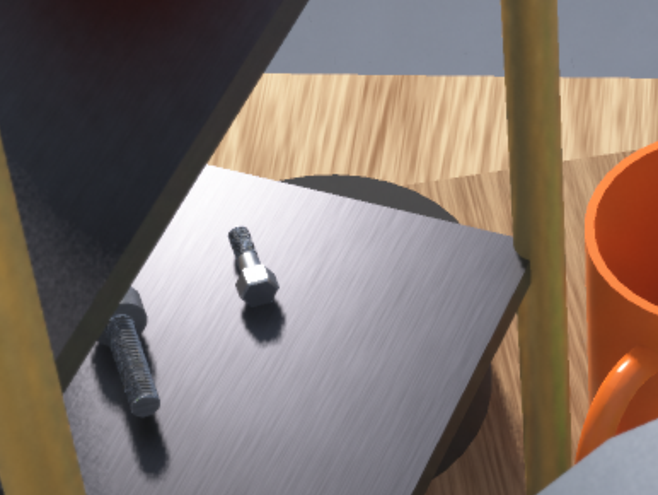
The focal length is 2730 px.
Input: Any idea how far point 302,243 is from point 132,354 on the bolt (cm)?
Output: 6
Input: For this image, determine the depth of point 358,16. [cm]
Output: 253
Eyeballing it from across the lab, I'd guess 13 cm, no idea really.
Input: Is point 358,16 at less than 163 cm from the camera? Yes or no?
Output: No
